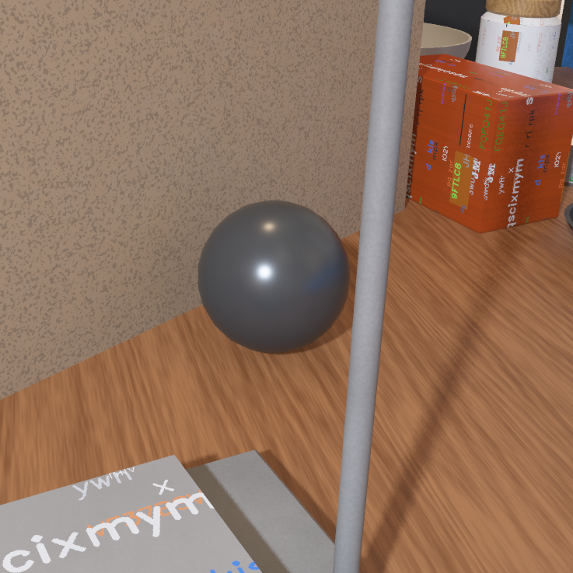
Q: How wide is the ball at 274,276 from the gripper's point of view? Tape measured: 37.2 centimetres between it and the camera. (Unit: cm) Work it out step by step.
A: Depth = 37.2 cm (your figure)
Opposite edges: (220, 222), (327, 330)
Span in the image = √((327 - 220)² + (330 - 222)²) = 152 px
Focal length ≈ 880 px
Physical span = depth · span in the image / focal length = 37.2 · 152 / 880 = 6.4 cm
